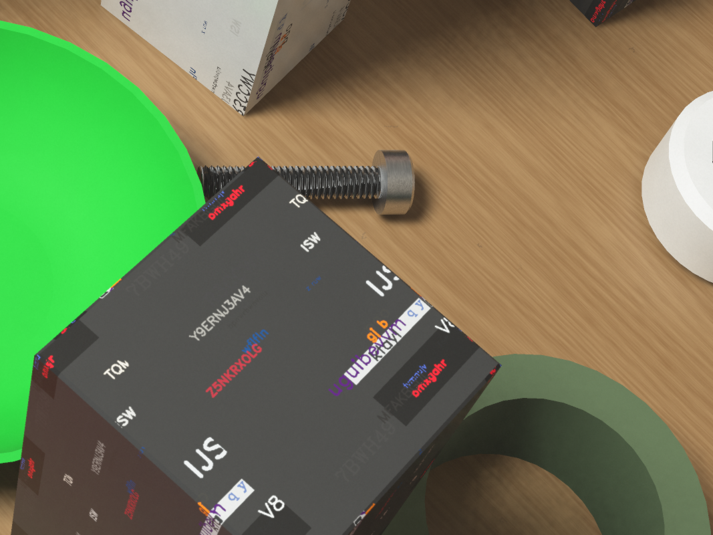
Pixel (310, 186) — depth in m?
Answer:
0.59
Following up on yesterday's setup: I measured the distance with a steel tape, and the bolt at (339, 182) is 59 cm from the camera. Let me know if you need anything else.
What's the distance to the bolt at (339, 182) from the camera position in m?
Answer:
0.59
